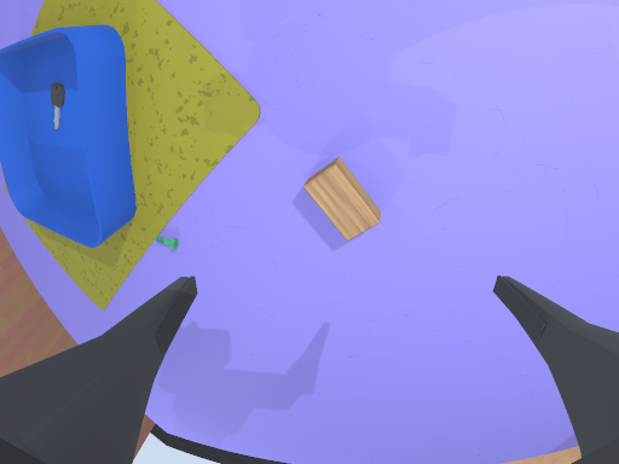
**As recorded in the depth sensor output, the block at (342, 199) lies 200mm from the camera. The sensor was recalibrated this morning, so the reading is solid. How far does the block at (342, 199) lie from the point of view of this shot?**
200mm

